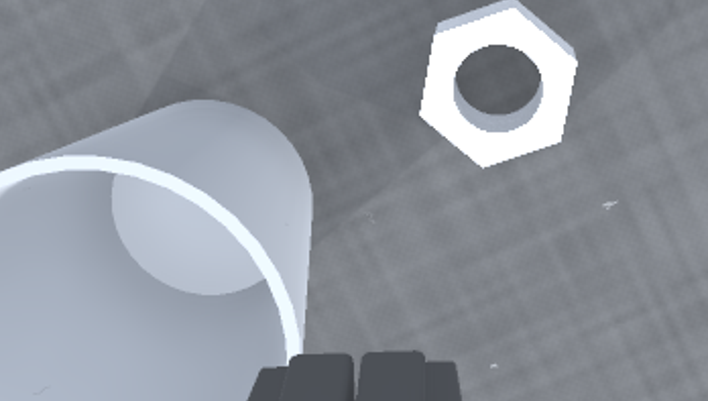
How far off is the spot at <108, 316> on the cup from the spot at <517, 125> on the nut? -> 0.123 m
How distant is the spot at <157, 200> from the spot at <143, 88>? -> 0.033 m
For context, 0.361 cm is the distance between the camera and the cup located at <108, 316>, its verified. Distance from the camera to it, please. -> 0.361 cm can't be right. It looks like about 0.361 m.
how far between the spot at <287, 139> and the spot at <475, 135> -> 0.058 m
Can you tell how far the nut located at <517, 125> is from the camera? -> 0.348 m
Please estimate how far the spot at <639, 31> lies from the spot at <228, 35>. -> 0.116 m
